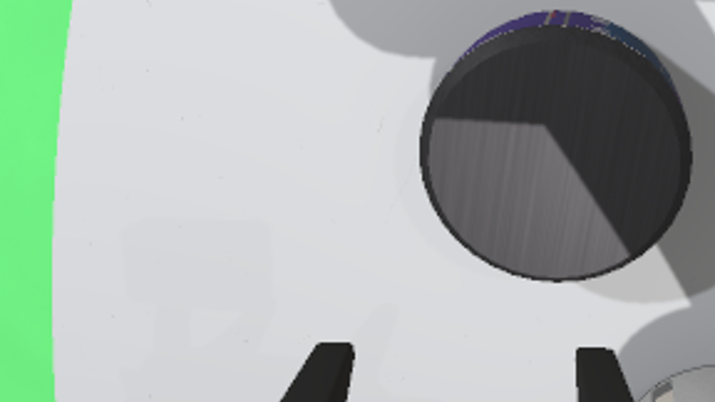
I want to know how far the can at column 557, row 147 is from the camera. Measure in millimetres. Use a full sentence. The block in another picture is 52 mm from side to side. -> The scene depth at the can at column 557, row 147 is 218 mm.
